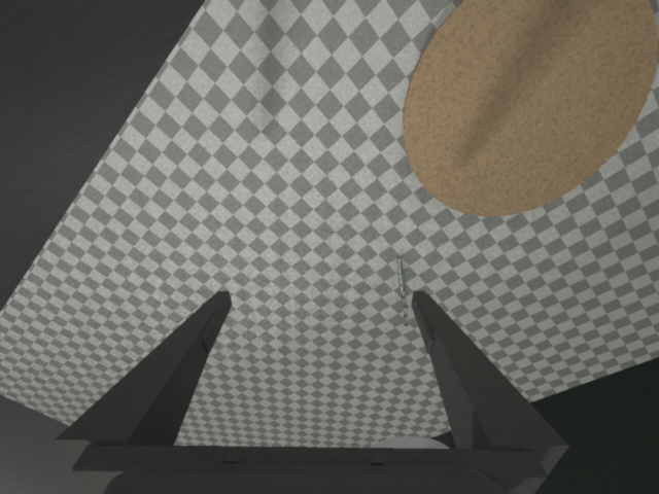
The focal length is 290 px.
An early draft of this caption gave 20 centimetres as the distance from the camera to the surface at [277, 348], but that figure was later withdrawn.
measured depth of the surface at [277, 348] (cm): 22.2
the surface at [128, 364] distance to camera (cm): 24.2
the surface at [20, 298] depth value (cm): 21
